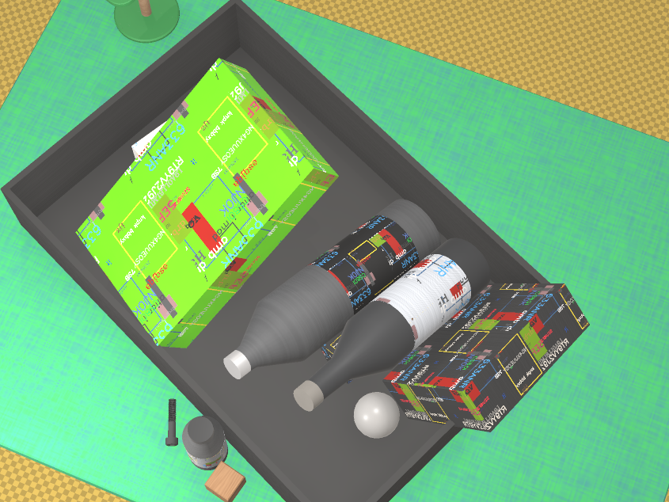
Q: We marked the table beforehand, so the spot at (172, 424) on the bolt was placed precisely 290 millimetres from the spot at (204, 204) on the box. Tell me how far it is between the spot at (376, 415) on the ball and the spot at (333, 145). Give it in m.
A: Roughly 0.39 metres.
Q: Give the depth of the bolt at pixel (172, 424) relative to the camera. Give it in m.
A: Roughly 1.62 metres.
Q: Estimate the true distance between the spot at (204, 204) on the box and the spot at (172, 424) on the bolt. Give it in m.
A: 0.29 metres.
